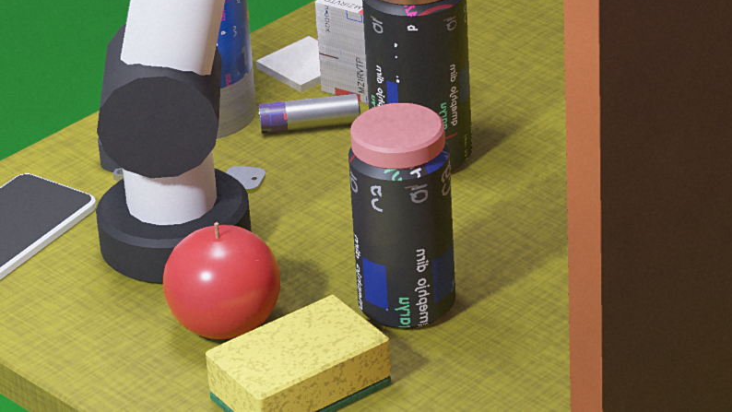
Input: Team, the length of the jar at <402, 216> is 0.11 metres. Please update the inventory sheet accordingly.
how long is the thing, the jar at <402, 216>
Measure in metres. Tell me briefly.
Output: 0.11 metres.
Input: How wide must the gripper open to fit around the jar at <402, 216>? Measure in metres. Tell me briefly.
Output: 0.05 metres
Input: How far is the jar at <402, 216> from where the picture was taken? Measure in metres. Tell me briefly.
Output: That's 1.21 metres.
